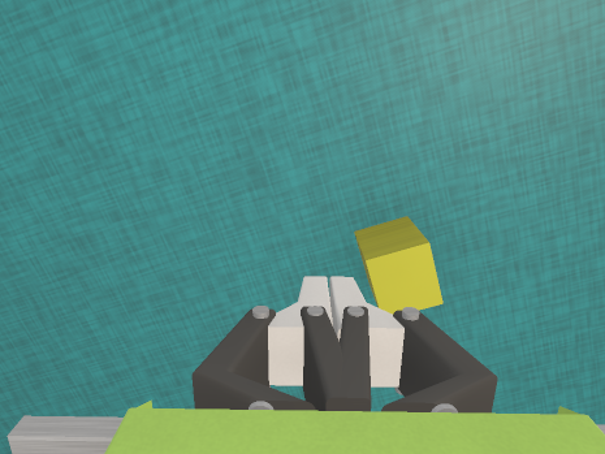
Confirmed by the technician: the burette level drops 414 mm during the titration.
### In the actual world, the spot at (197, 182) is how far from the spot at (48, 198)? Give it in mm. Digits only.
69

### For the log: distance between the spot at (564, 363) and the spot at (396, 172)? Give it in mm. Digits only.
141

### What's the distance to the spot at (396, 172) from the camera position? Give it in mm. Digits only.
182

